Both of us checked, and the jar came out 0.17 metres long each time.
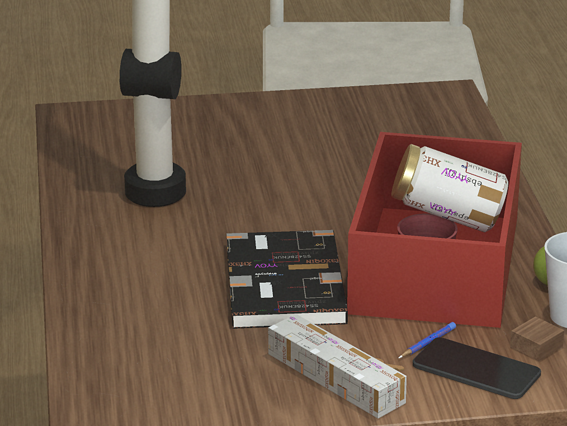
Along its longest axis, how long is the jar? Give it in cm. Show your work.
True size: about 17.0 cm (from the question)
There's nothing to calculate: the length is 17.0 cm.
